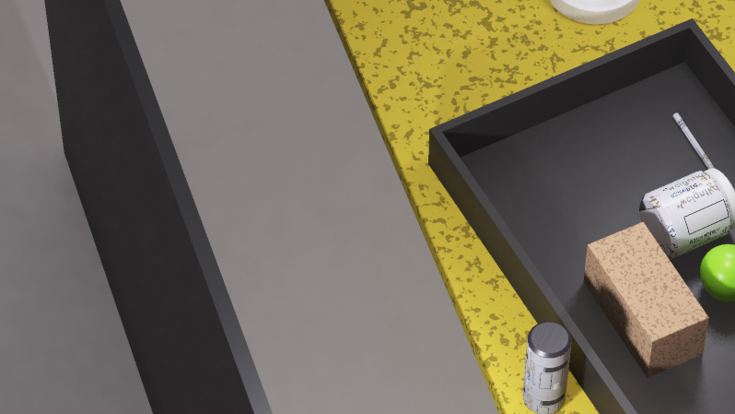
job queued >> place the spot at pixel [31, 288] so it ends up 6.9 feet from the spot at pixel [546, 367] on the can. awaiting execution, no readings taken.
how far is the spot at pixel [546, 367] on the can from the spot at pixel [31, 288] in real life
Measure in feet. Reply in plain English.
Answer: 4.2 feet or so.
